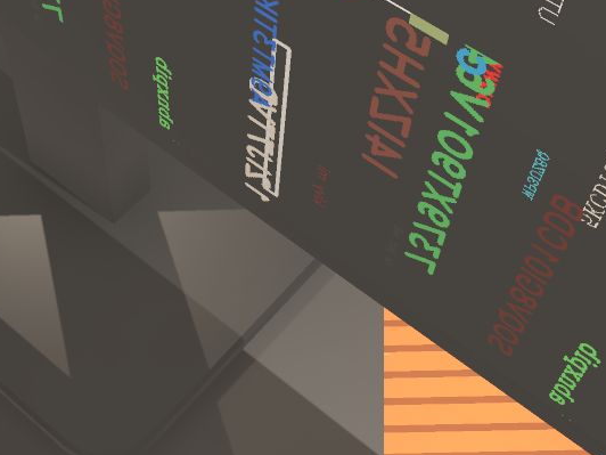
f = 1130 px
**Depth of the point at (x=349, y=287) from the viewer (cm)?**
51.5cm

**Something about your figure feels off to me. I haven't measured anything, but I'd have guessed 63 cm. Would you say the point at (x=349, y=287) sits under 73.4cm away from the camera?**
Yes

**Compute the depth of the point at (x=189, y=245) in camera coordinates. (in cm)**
50.9cm

